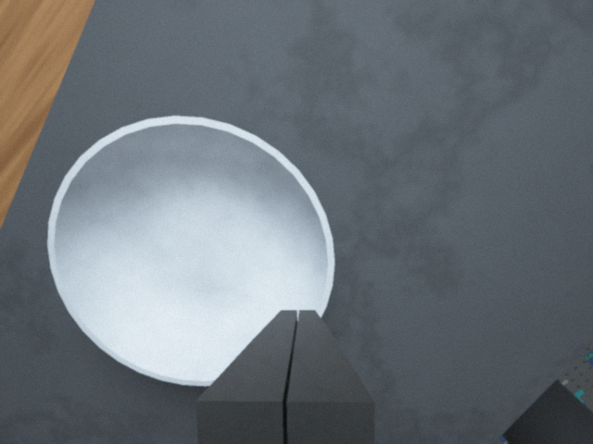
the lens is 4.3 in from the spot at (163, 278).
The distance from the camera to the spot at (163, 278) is 4.3 in.
